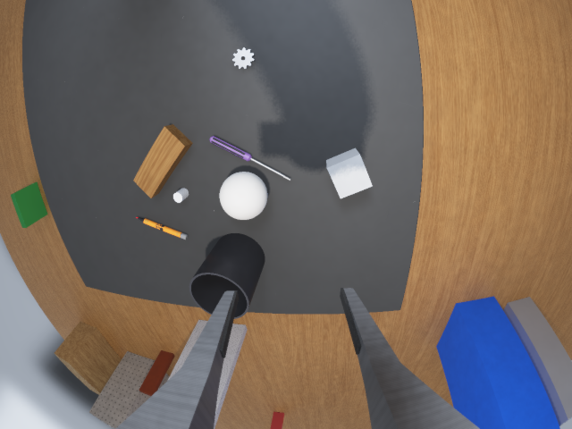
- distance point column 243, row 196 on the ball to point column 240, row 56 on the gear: 18.9cm
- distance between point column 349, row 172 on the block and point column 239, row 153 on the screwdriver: 15.2cm
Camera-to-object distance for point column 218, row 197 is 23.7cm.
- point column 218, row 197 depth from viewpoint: 23.7cm
